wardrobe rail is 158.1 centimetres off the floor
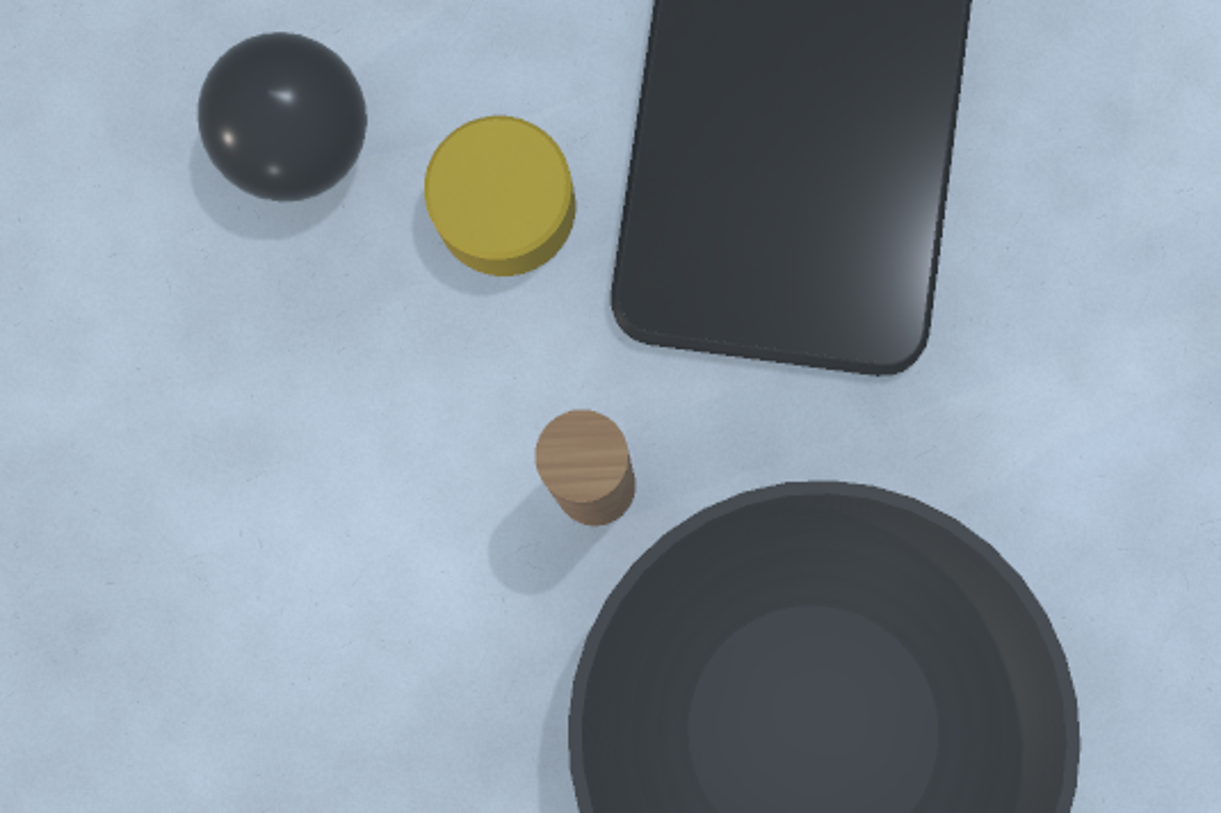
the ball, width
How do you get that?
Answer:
Depth ≈ 42.1 cm
Edge pixels: (201, 90), (361, 143)
Apparent size = √((361 − 201)² + (143 − 90)²) = 169 px
Focal length ≈ 1810 px
Physical size = depth × apparent size / focal length = 42.1 × 169 / 1810 = 3.9 cm
